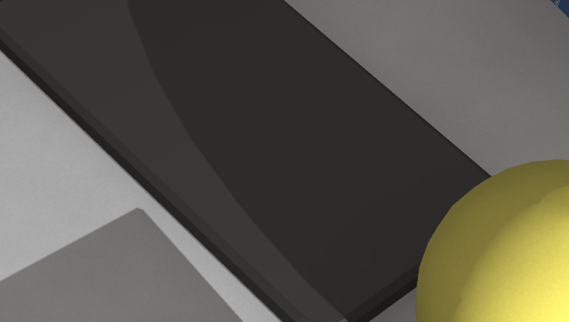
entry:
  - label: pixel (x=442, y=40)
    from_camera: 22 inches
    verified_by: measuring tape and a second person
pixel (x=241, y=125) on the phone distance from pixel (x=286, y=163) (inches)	0.7
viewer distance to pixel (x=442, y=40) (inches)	22
